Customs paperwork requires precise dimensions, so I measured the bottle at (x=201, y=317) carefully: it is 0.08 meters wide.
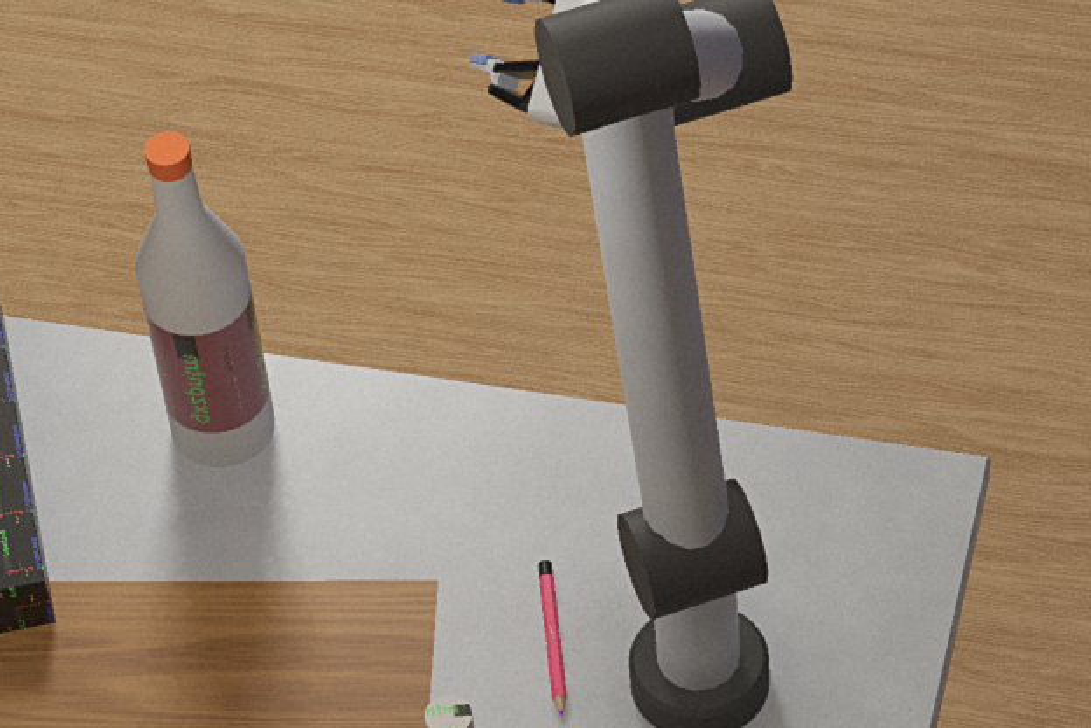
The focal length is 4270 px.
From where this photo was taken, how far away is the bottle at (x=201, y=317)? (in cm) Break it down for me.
Real size ≈ 8.0 cm (your figure)
Endpoints: (143, 309), (251, 288)
Size in the image = √((251 - 143)² + (309 - 288)²) = 110 px
Depth = focal length · real size / size in the image = 4270 · 8.0 / 110 = 310.5 cm
